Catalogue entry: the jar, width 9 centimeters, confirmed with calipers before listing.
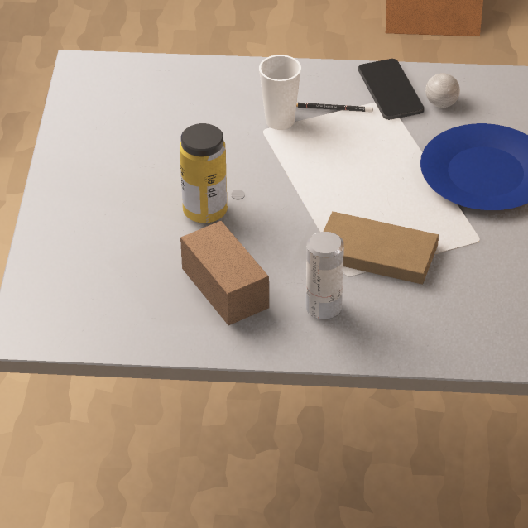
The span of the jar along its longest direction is 21 centimeters.
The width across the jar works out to 9 centimeters.
